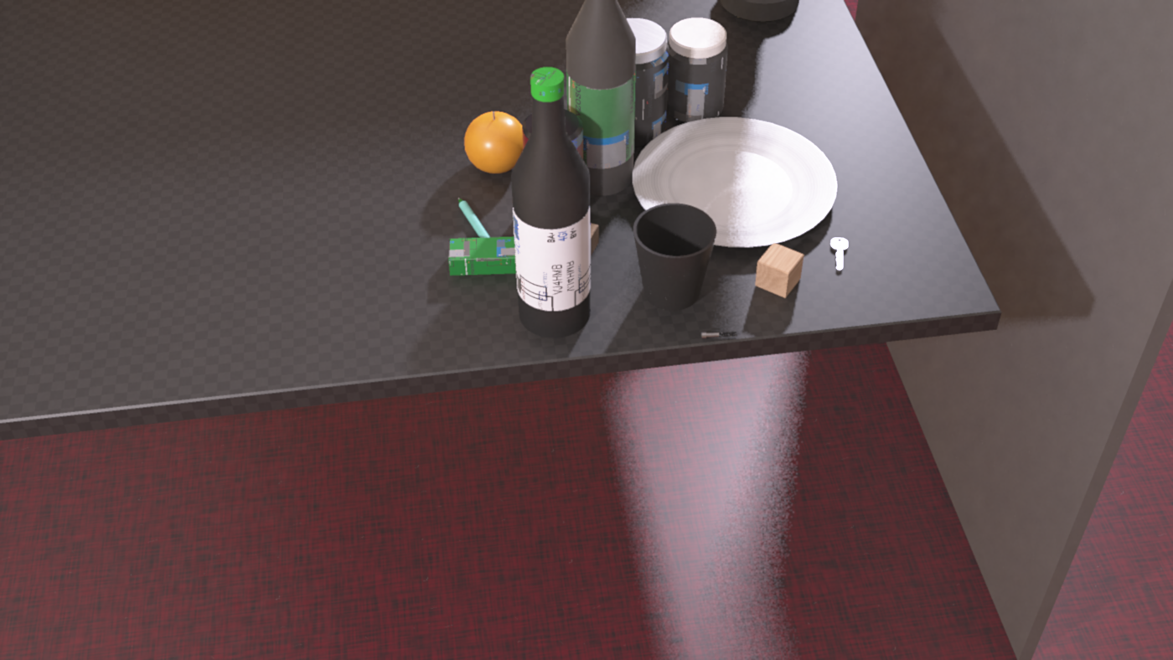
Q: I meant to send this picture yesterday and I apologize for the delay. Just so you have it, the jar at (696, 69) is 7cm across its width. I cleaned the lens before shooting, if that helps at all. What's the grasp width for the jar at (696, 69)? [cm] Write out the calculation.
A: Physical size = 7.0 cm (given)
There's nothing to calculate: the width is 7.0 cm.
